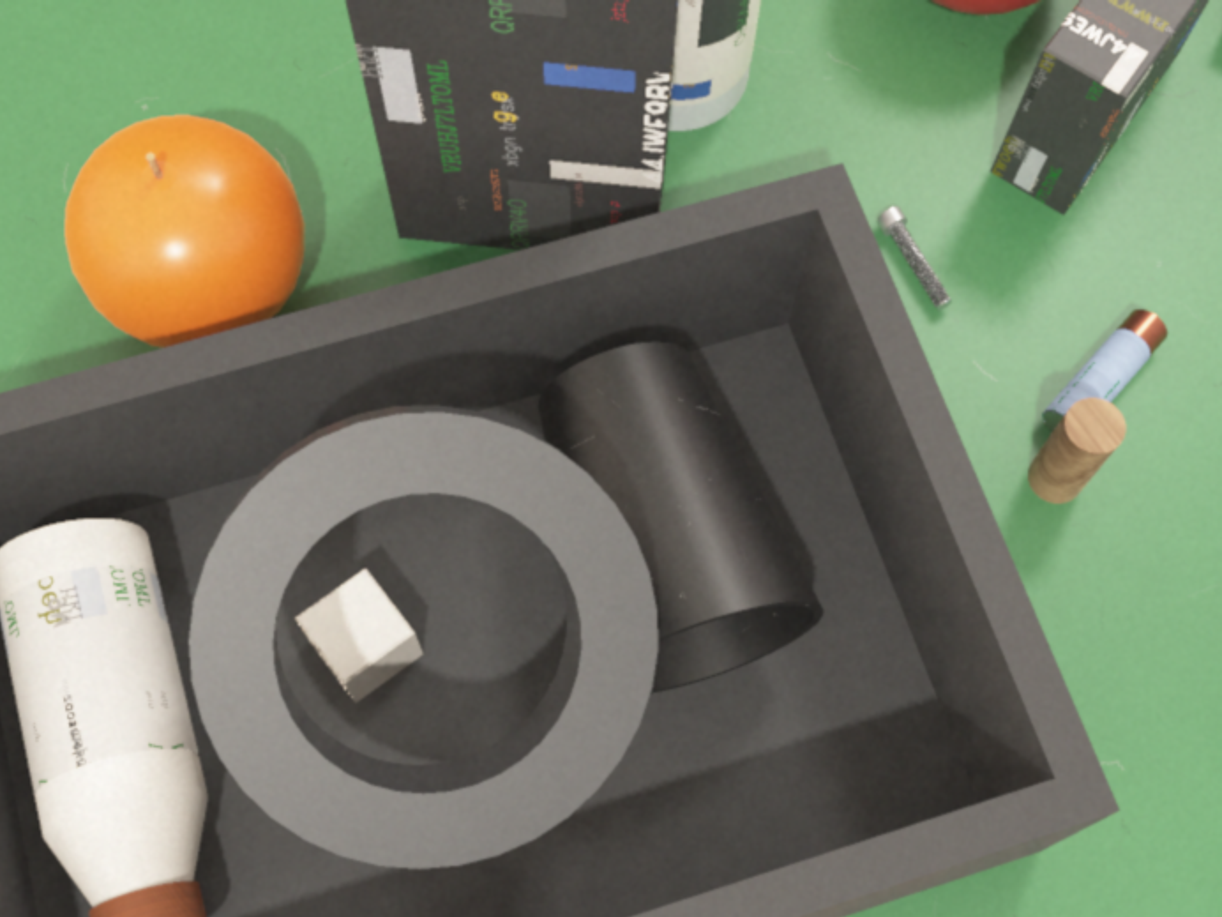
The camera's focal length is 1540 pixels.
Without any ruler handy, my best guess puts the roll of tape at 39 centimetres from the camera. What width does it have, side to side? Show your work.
Distance ≈ 38.1 cm
Edges: (217, 536), (629, 742)
Size in the image = √((629 − 217)² + (742 − 536)²) = 461 px
Actual size = distance × size in the image ÷ focal length = 38.1 × 461 ÷ 1540 = 11.4 cm
